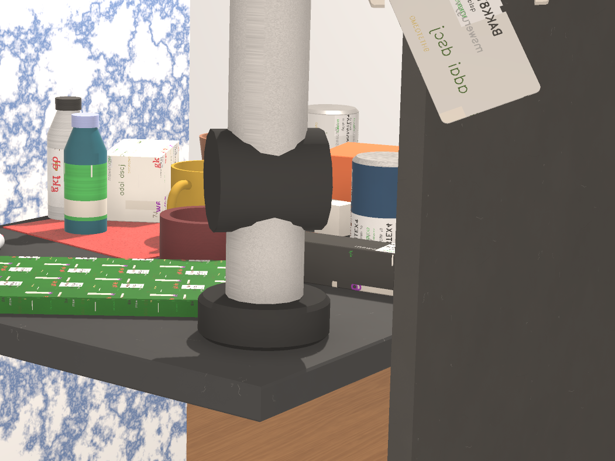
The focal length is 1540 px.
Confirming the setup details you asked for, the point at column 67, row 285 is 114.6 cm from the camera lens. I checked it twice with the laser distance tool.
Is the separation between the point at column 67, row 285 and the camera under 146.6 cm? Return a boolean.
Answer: true
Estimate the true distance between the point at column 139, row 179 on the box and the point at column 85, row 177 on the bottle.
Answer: 7.3 cm
